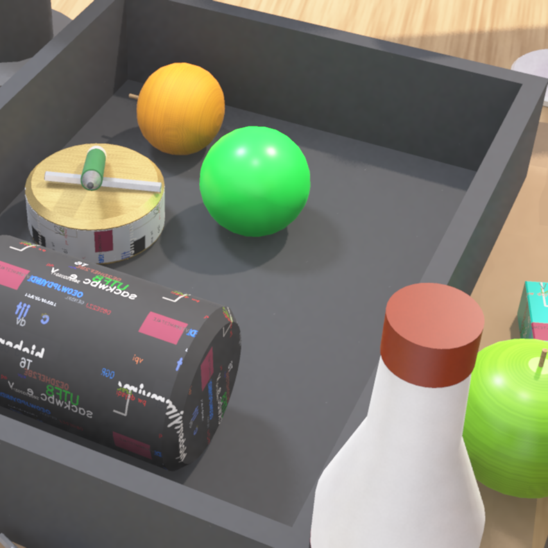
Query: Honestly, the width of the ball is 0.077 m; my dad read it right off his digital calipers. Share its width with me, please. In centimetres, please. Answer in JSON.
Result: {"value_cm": 7.7}
